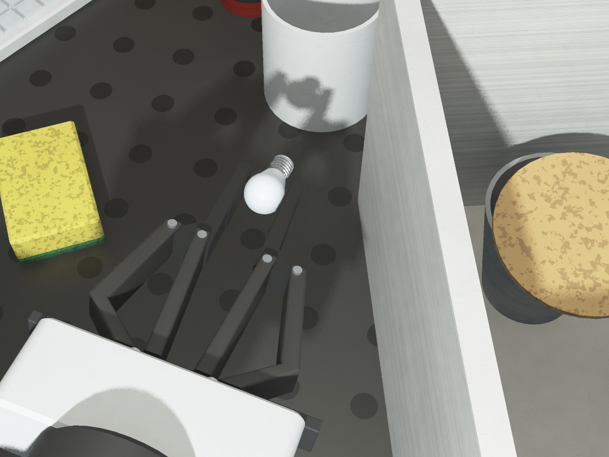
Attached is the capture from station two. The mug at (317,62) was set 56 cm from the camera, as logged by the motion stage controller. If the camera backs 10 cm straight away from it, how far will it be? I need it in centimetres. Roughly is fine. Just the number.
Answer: 66
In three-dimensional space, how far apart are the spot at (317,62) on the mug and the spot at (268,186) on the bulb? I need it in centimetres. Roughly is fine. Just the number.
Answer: 17
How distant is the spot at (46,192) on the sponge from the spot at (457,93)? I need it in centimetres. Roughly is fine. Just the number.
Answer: 25
